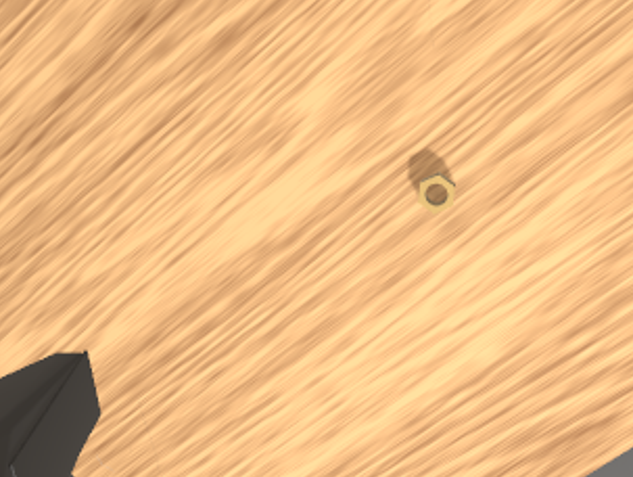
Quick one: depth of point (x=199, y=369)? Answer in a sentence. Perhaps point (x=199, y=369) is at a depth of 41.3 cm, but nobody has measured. In camera coordinates, point (x=199, y=369) has a depth of 30.6 cm.
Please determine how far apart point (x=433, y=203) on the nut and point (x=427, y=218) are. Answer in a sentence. Measured point to point, point (x=433, y=203) on the nut and point (x=427, y=218) are 0.8 cm apart.
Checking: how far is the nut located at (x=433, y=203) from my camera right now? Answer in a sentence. Along the camera's viewing axis, the nut located at (x=433, y=203) is 26.3 cm out.
